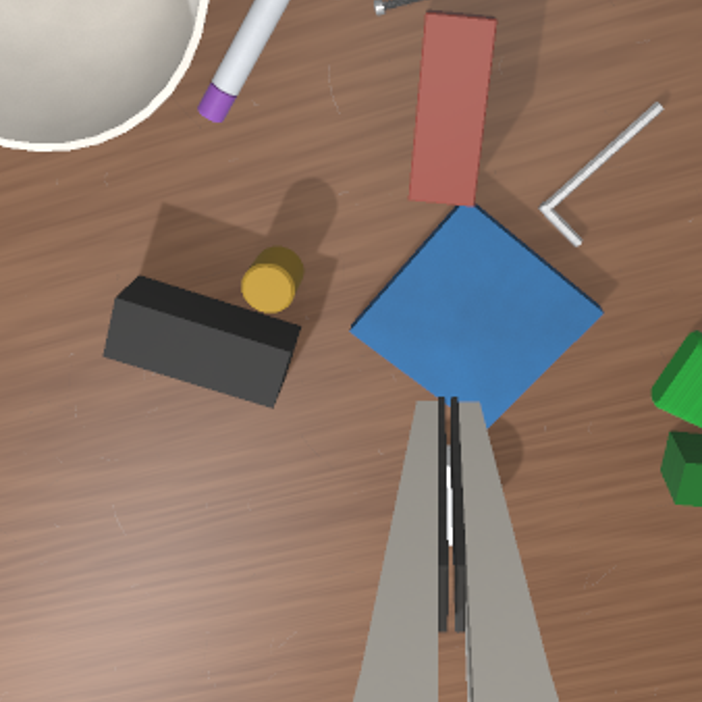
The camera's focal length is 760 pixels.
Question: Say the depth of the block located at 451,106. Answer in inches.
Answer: 11.3 in

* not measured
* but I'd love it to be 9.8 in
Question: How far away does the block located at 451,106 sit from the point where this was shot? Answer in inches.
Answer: 11.3 in

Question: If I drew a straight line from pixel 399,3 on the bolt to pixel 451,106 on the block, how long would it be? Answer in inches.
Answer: 2 in

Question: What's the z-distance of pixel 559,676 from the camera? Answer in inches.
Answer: 17.9 in

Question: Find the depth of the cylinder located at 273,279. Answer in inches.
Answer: 13.2 in

